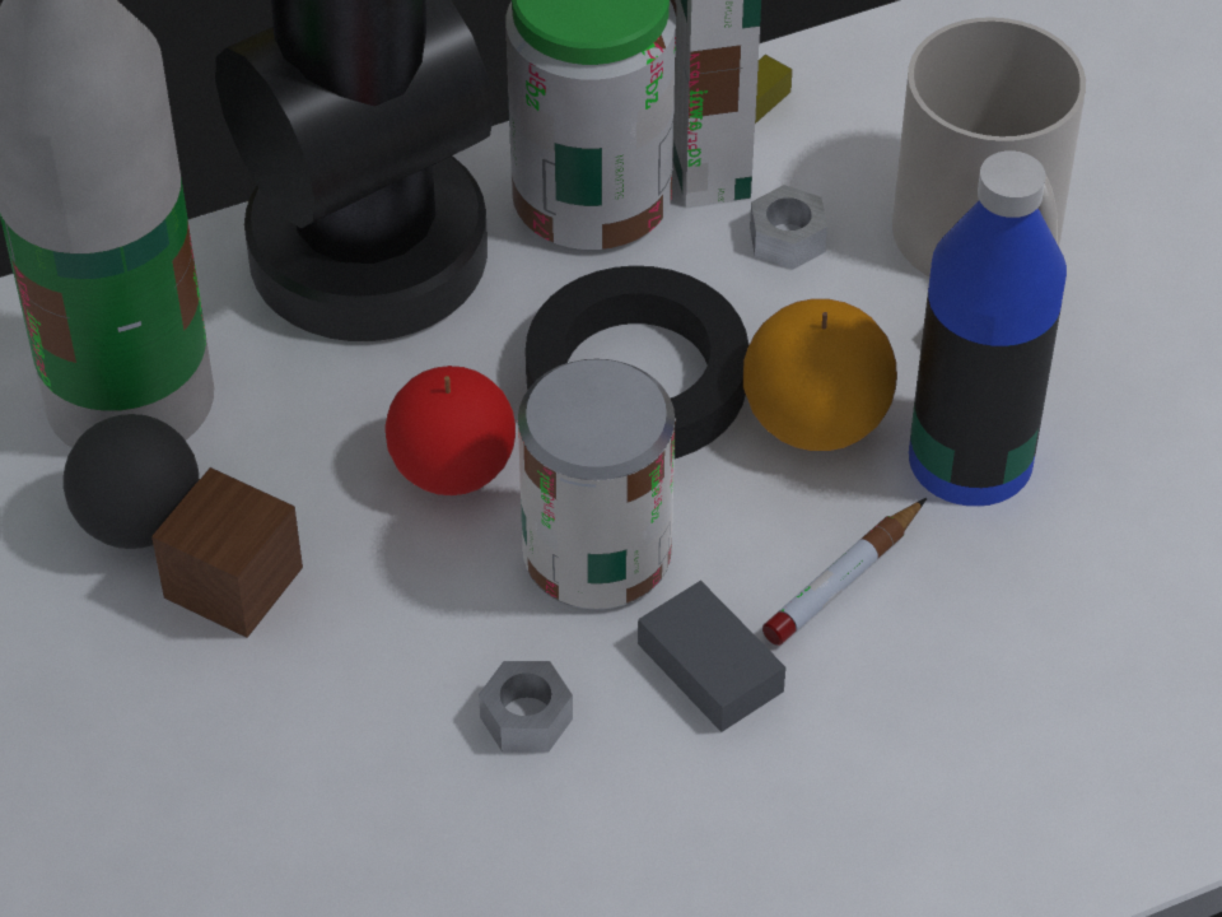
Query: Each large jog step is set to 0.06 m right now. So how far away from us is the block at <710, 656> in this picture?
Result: 1.42 m
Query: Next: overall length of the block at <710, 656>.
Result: 0.07 m
